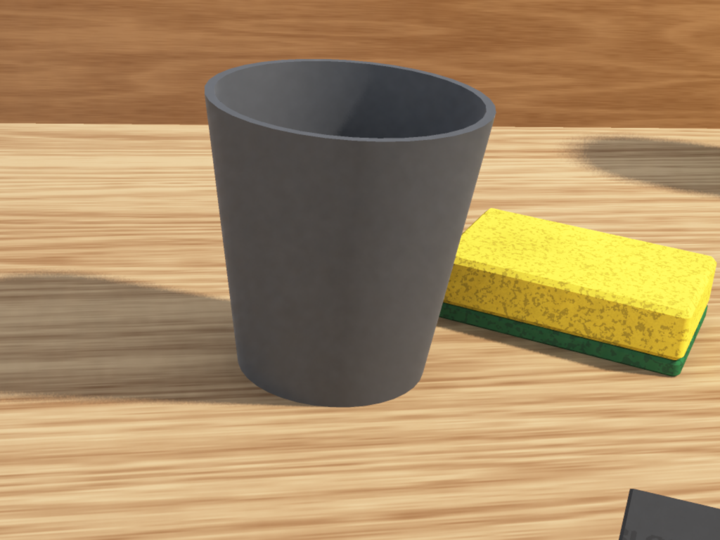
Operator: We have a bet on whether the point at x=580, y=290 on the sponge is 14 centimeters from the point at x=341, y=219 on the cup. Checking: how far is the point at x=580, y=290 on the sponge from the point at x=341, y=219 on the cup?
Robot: 11.5 centimeters
